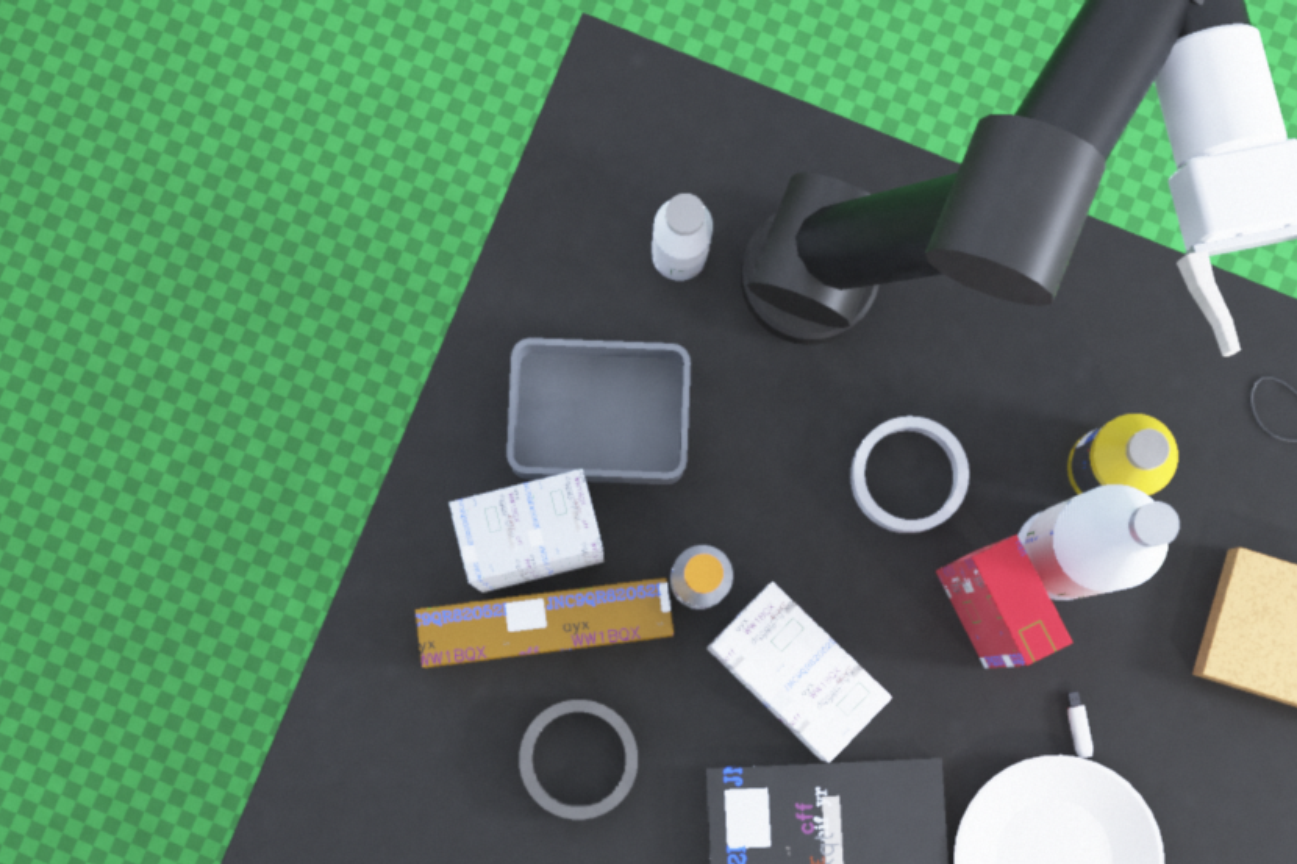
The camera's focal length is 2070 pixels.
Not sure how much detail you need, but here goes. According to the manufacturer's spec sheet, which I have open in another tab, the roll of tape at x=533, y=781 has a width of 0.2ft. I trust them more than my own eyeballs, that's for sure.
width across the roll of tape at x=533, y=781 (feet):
0.2
